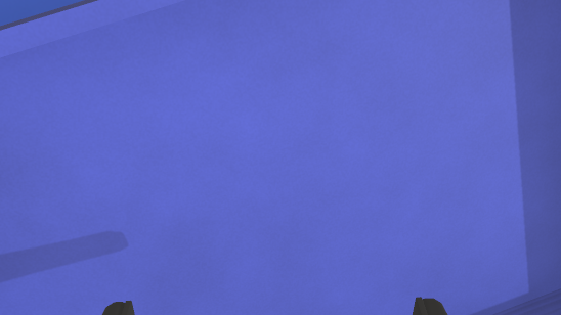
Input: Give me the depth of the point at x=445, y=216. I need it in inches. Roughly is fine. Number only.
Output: 7
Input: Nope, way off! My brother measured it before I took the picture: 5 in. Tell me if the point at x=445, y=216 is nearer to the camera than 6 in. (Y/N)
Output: Y.
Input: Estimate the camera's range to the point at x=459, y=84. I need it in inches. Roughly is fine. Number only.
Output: 4
